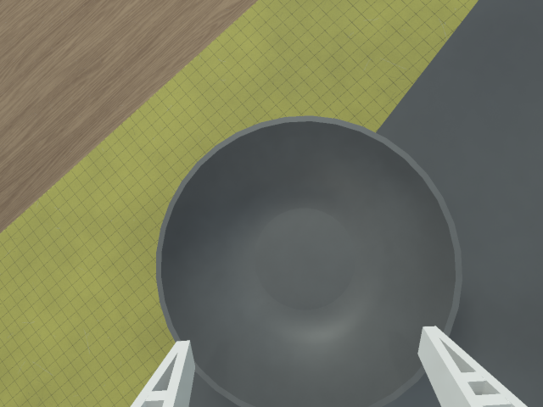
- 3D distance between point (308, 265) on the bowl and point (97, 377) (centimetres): 16.1
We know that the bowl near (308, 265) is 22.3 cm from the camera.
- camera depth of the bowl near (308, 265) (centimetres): 22.3
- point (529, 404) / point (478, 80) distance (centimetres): 19.3
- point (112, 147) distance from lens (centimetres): 25.1
